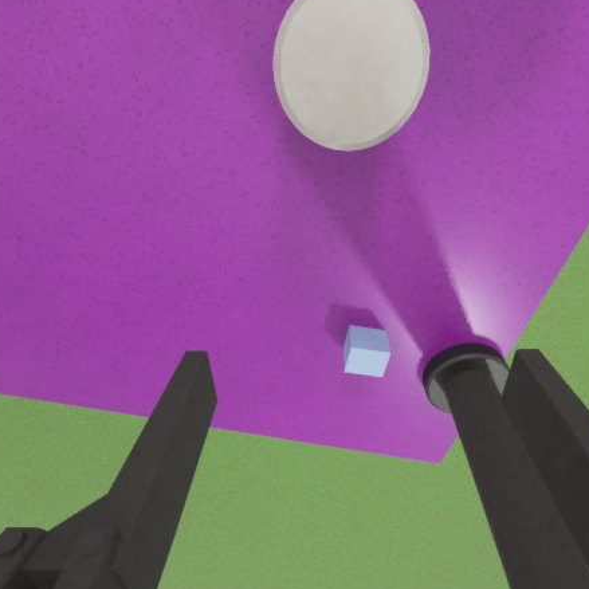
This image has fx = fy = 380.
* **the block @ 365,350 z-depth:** 36.1 centimeters.
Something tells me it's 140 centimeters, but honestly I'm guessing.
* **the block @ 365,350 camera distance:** 36.1 centimeters.
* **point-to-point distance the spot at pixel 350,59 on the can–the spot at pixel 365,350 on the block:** 24.9 centimeters.
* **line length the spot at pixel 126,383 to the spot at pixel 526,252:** 44.4 centimeters.
